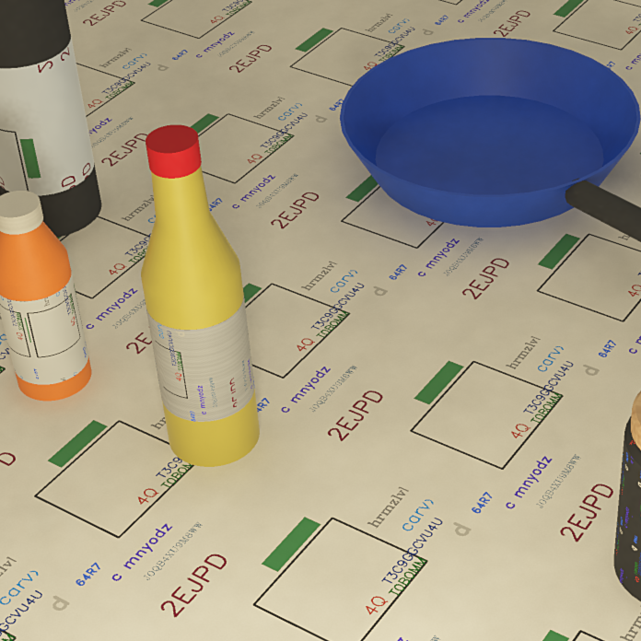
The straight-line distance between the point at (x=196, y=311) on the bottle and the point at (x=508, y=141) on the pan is 44.2 centimeters.
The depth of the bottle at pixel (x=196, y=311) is 93.1 centimeters.
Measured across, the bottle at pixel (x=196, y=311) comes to 5.8 centimeters.
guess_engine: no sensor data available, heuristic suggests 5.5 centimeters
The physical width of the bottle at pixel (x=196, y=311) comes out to 5.8 centimeters.
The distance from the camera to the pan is 129.3 centimeters.
